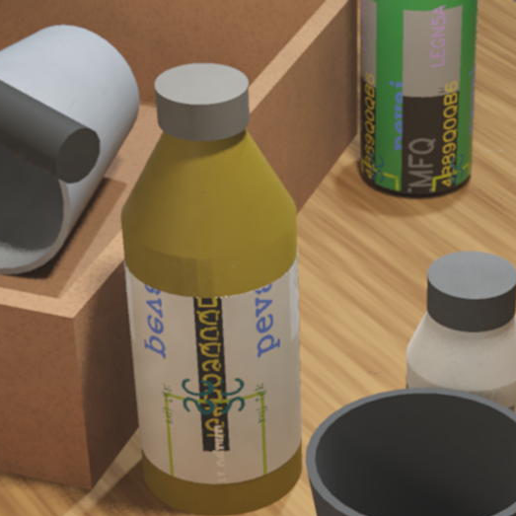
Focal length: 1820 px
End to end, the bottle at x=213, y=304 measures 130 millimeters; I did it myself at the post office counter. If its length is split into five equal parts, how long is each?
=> That would be 26 millimeters.
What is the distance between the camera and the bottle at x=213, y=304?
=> The depth is 486 millimeters.
